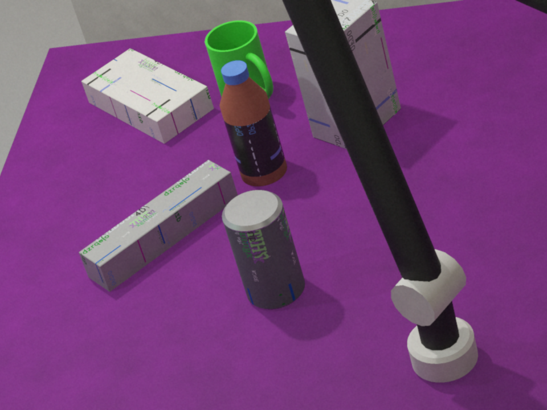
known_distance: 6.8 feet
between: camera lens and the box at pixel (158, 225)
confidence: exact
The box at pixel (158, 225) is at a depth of 6.8 feet.
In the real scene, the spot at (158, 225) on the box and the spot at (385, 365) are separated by 1.2 feet, point to point.
